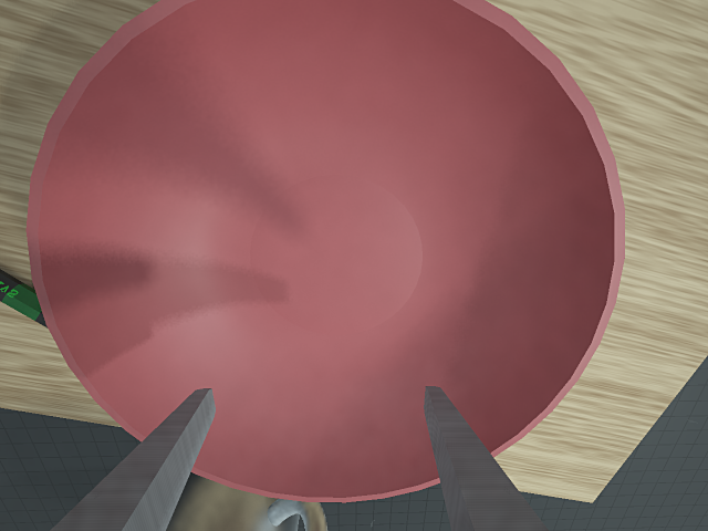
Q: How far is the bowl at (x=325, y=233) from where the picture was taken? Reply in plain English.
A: Roughly 5.7 inches.
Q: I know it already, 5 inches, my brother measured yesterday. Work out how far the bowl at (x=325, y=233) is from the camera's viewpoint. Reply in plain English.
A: No need to estimate: it's 5 inches.
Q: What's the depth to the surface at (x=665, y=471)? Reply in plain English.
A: The depth is 7.4 inches.
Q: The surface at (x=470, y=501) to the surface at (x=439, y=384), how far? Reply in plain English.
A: Straight line: 3.2 inches.
